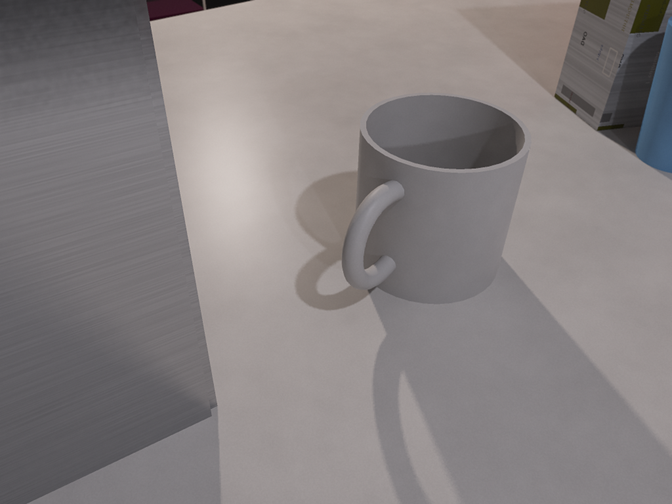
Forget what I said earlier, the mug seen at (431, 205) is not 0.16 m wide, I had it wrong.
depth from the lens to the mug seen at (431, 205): 0.266 m
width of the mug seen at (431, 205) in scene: 0.078 m
